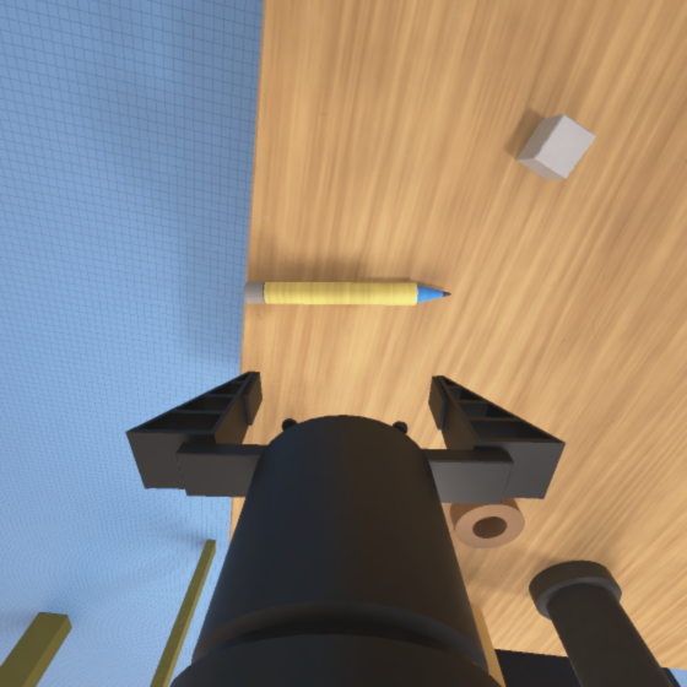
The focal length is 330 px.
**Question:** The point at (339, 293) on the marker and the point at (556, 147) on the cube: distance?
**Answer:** About 13.9 cm

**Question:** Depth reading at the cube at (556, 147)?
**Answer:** About 17 cm

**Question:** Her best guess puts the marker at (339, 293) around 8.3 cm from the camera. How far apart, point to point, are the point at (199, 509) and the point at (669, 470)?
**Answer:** About 150.6 cm

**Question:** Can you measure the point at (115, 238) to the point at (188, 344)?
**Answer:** About 34.1 cm

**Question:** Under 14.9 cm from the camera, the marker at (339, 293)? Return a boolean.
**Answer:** False

